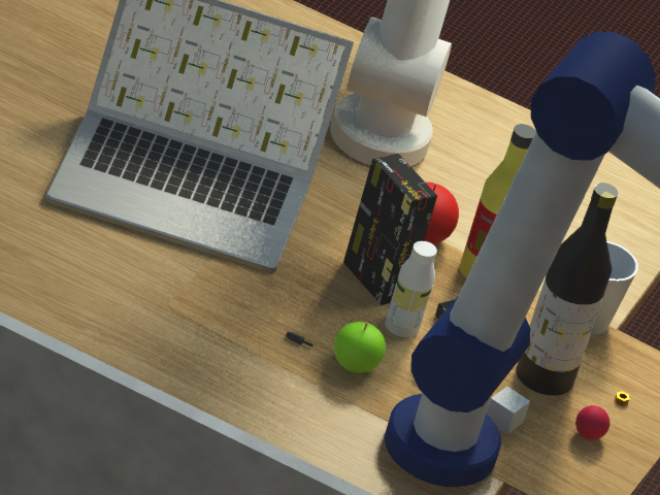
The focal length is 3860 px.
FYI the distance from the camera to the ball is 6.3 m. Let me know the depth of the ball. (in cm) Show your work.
Distance = 630.0 cm (as stated)
Answer: 630.0 cm
